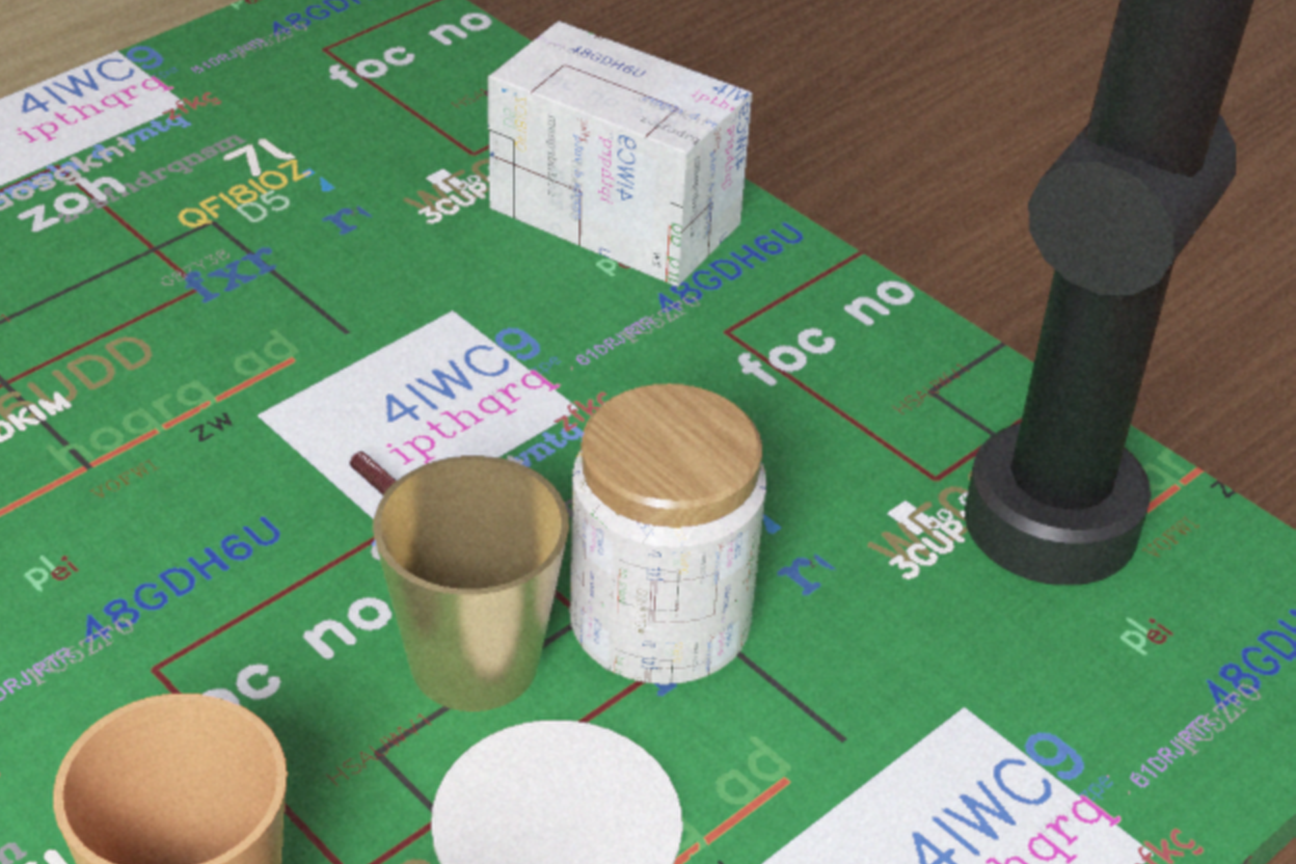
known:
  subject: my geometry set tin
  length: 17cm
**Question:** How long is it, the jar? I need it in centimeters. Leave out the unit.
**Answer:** 12.4

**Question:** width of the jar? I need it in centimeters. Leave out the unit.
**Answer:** 7.4

